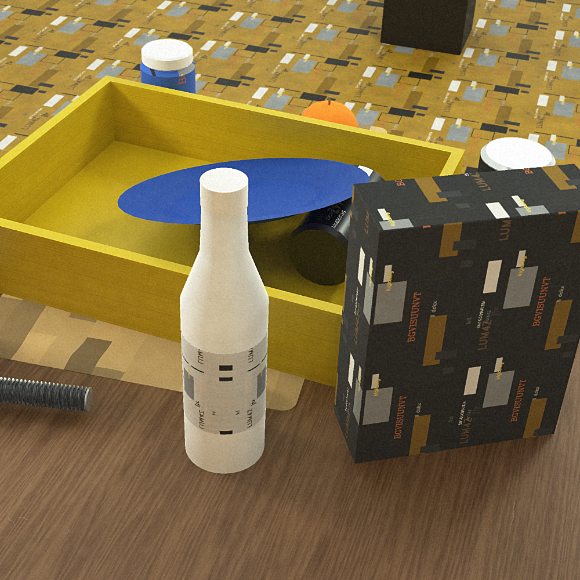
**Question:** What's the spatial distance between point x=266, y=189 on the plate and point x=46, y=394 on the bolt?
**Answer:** 12.1 in

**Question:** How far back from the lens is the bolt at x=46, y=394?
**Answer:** 30.3 in

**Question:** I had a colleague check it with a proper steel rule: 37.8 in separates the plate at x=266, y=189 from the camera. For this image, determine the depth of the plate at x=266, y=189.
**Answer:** 37.8 in

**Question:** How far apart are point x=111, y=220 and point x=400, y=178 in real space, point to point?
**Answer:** 11.6 in

